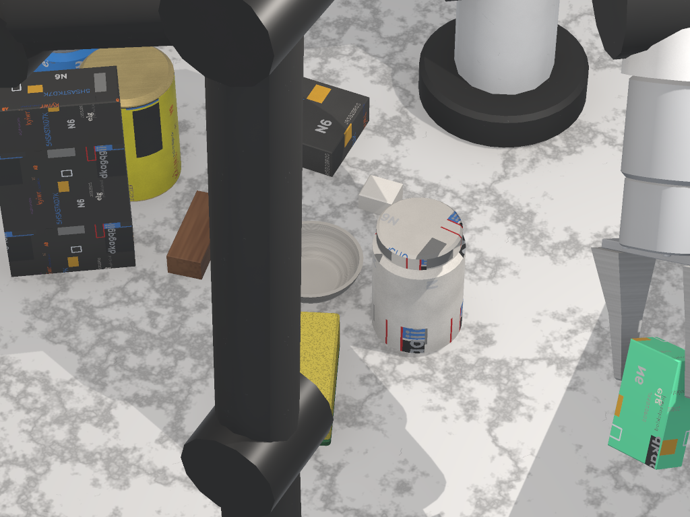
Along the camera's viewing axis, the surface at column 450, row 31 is 1.91 meters out.
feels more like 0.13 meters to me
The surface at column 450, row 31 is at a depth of 1.91 meters.
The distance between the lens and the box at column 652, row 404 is 1.44 meters.
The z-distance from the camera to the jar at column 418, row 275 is 1.65 meters.
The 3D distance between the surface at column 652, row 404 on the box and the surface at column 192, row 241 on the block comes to 0.46 meters.
